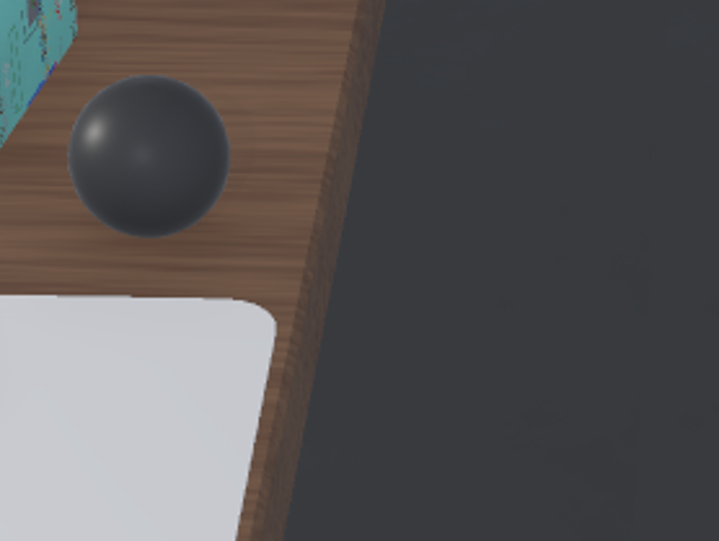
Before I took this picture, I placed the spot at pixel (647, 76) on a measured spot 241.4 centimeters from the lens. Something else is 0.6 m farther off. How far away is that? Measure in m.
3.014 m.
